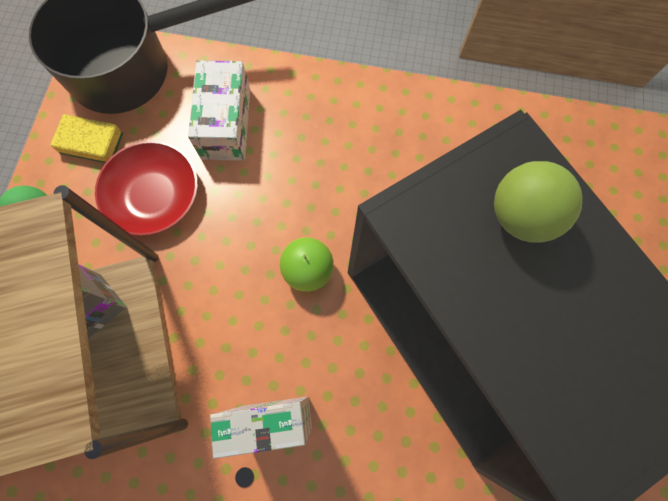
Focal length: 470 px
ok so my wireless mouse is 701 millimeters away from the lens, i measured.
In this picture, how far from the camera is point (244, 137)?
722 millimeters.
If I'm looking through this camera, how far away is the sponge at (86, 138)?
704 millimeters.
